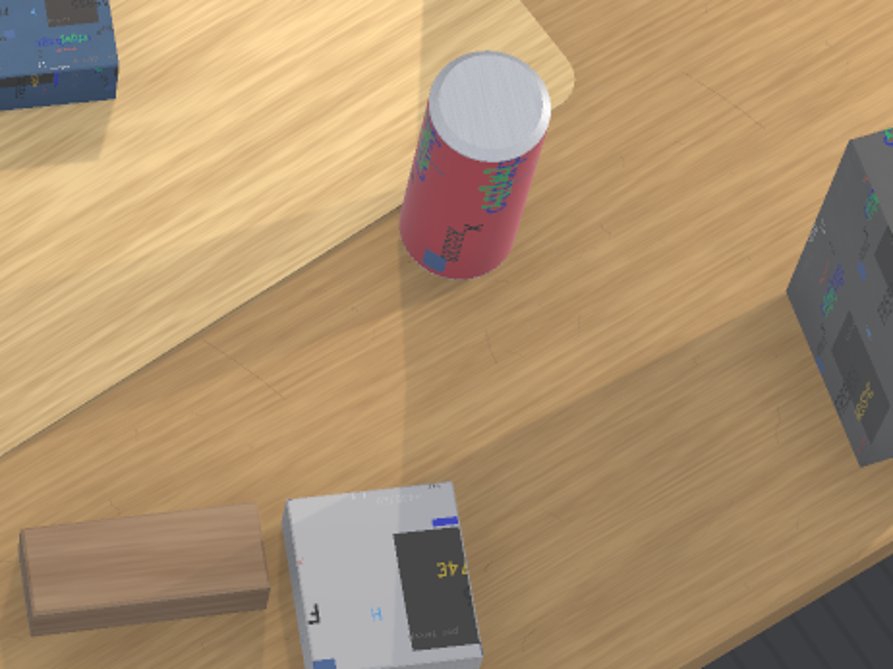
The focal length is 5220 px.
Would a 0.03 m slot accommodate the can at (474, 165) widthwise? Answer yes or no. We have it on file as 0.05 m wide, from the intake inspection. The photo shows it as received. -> No
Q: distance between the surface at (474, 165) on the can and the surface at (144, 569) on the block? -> 0.22 m
